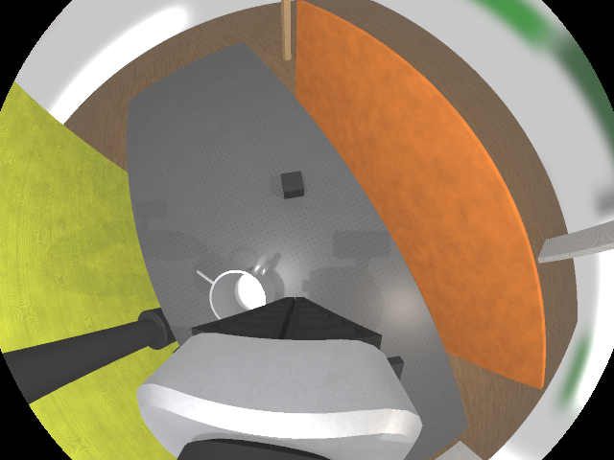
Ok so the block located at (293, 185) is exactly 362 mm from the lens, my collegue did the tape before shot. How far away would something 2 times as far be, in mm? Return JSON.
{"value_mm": 724}
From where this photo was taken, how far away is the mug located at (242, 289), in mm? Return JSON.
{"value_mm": 354}
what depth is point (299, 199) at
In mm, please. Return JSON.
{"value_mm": 397}
